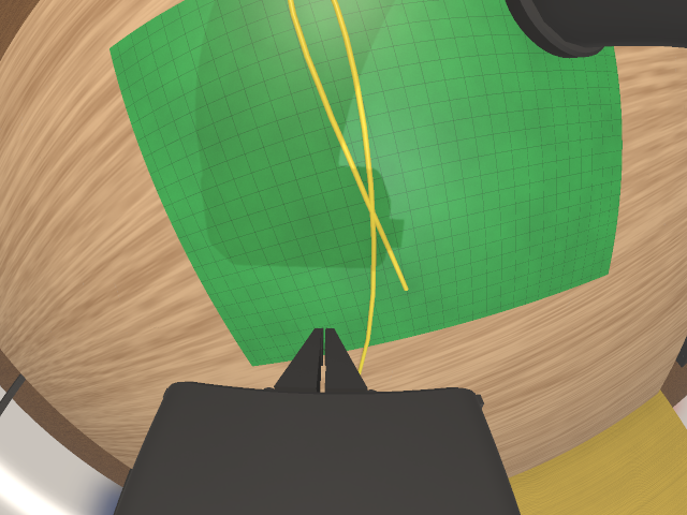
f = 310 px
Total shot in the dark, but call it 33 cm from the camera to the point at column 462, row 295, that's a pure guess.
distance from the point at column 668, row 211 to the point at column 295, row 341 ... 42 cm
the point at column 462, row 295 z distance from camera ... 23.6 cm
